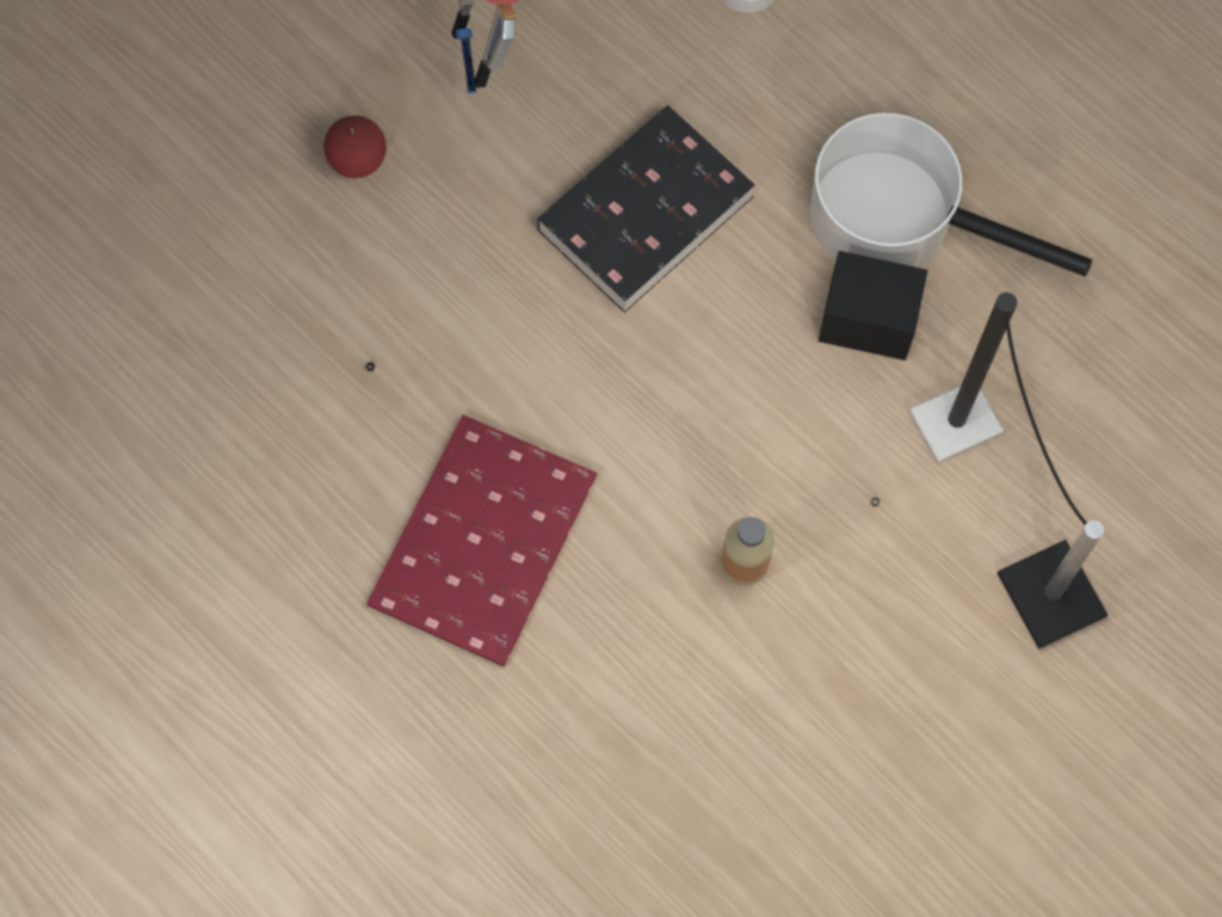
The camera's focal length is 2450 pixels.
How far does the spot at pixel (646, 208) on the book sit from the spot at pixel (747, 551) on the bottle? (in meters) 0.46m.
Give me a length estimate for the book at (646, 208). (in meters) 0.22m.
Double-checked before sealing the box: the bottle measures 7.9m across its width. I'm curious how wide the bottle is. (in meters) I think there's been a mix-up: it looks like 0.05m, not 7.9m.
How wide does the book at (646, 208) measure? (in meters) 0.15m.
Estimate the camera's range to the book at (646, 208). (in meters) 2.88m.
